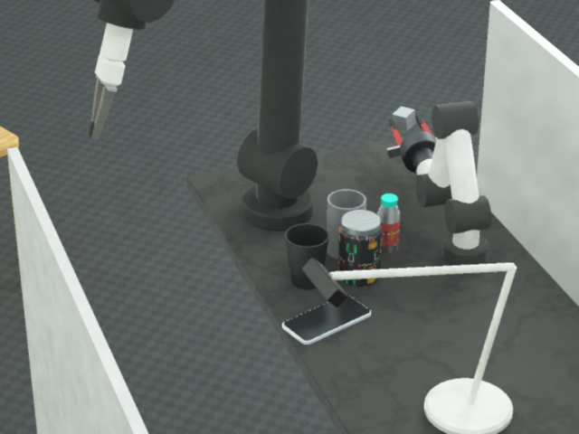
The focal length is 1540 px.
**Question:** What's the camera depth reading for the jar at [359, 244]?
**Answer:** about 2.79 m

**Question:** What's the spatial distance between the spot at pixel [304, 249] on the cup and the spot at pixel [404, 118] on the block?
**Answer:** about 0.51 m

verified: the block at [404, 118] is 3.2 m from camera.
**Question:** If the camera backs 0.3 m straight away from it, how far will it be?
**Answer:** 3.5 m

